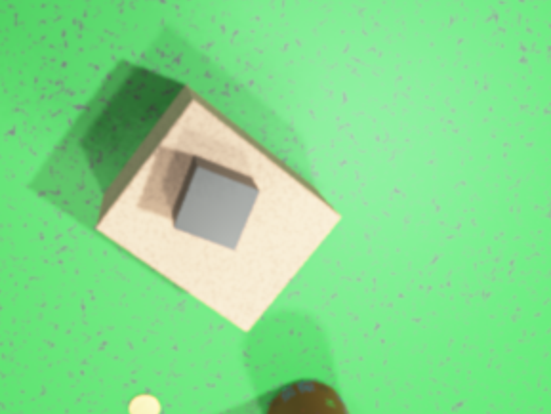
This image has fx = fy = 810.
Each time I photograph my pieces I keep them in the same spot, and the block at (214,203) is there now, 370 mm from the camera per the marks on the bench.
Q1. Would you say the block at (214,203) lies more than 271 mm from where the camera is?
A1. Yes.

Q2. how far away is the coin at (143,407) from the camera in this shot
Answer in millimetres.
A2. About 498 mm.

